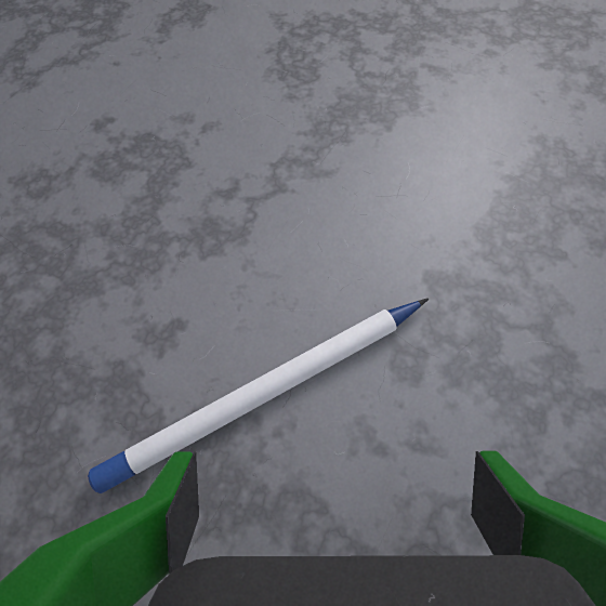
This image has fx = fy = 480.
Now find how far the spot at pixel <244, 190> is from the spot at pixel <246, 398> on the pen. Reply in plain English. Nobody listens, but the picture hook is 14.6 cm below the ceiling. I get 10.2 cm.
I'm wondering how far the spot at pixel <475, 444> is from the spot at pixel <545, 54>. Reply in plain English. 21.6 cm or so.
